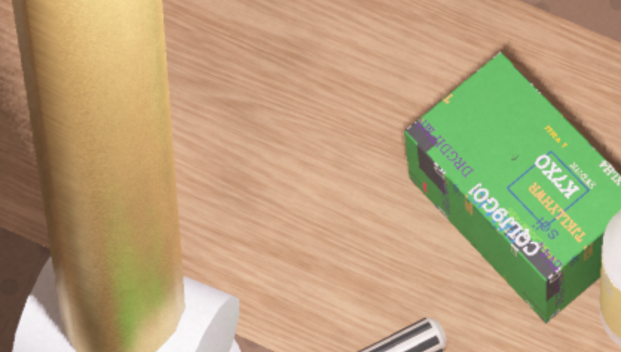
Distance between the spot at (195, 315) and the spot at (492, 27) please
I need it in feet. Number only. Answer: 1
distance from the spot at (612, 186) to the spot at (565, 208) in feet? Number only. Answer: 0.1
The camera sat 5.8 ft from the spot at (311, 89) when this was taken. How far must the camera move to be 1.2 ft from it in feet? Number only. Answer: 4.6
